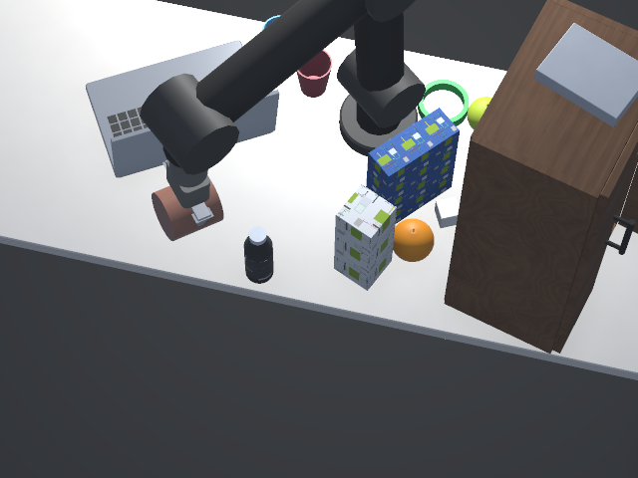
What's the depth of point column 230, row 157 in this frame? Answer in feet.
around 11.2 ft

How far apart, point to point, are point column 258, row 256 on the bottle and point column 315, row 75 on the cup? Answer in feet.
around 1.5 ft

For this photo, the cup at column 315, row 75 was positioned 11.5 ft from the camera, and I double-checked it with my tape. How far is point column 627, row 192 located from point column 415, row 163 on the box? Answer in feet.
around 1.2 ft

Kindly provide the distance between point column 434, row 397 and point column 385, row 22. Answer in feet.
around 3.9 ft

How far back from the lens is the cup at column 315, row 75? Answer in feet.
11.5 ft

